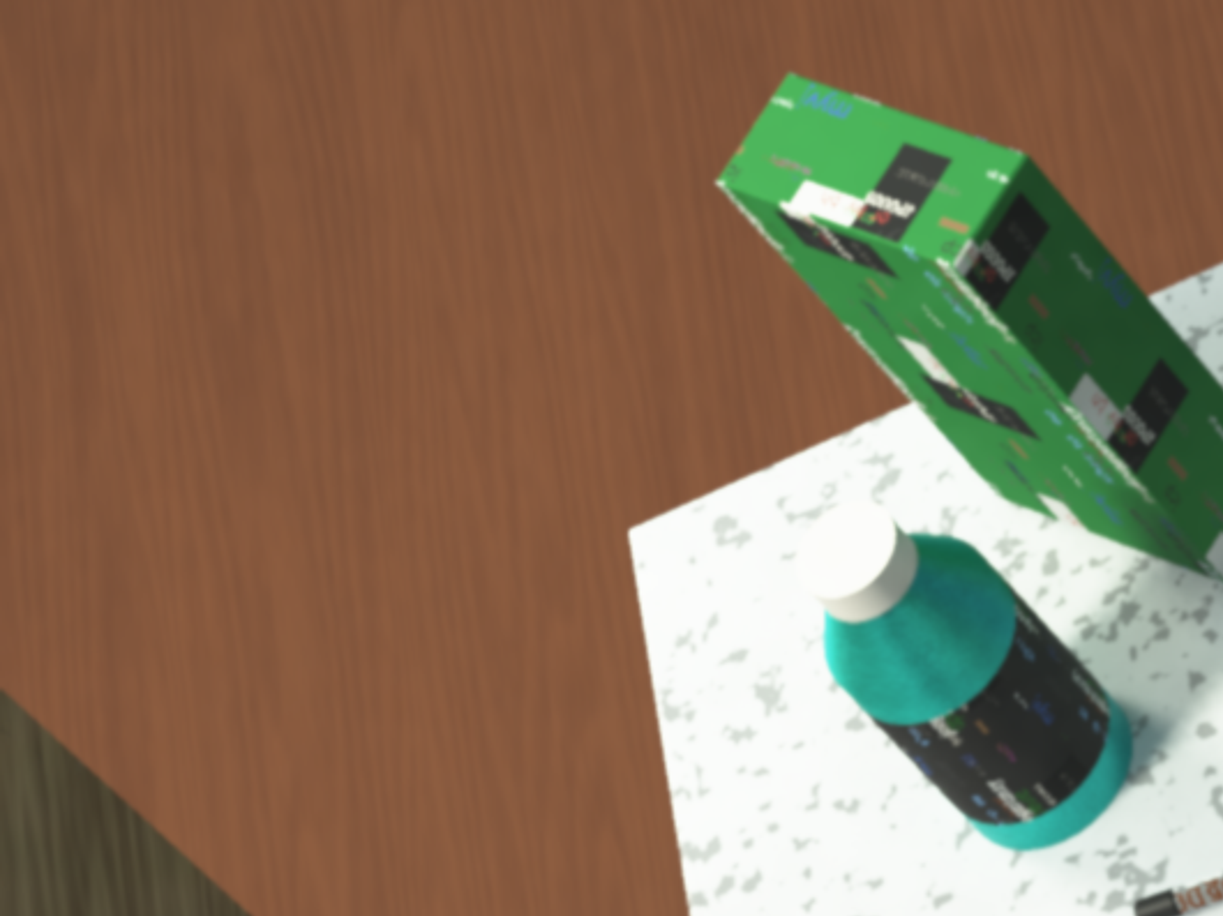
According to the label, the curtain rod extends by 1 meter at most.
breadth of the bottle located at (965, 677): 0.05 meters
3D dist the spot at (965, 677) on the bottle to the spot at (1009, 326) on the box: 0.1 meters
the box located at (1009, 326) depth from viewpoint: 2.32 meters
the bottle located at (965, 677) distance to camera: 2.34 meters
